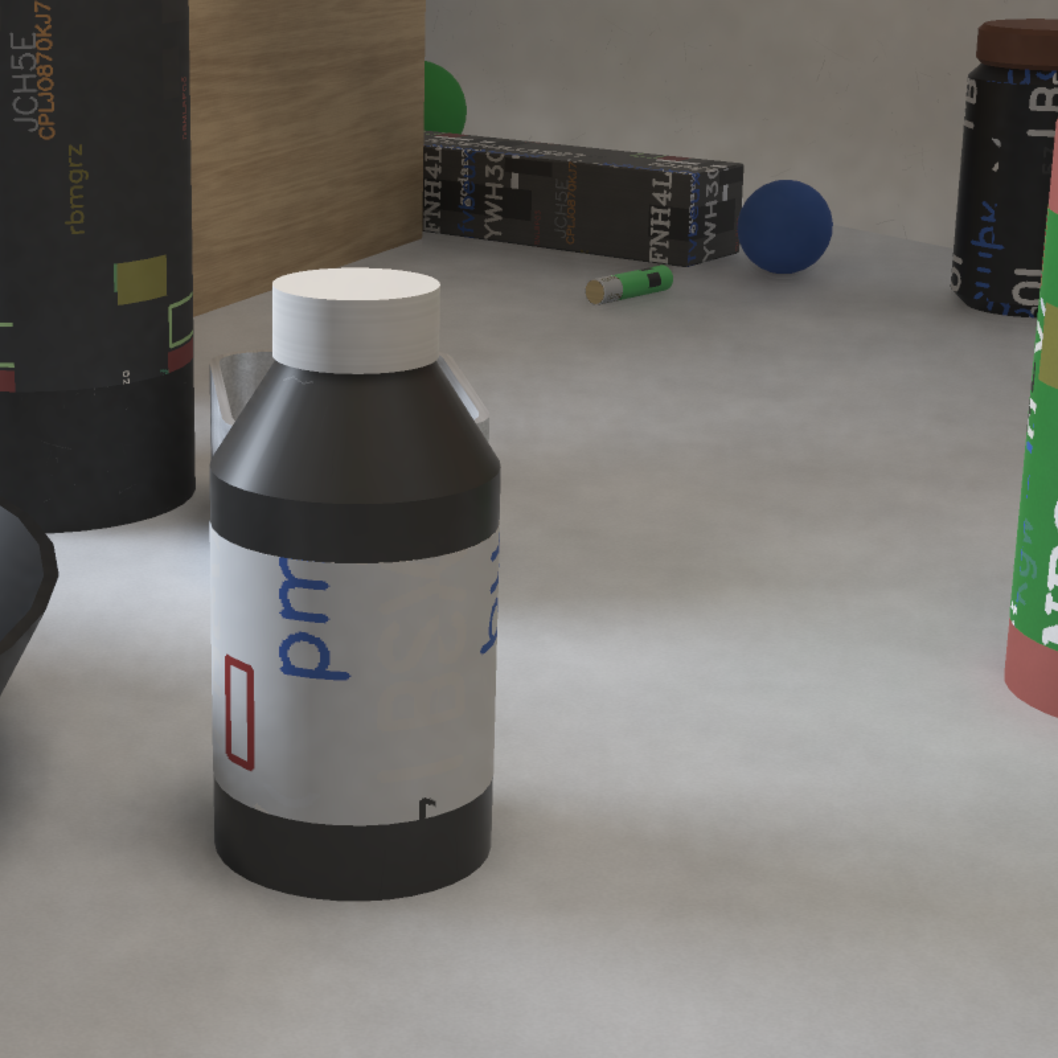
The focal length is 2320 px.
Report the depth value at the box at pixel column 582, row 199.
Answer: 103.2 cm
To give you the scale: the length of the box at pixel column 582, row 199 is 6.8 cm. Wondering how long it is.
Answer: 6.8 cm
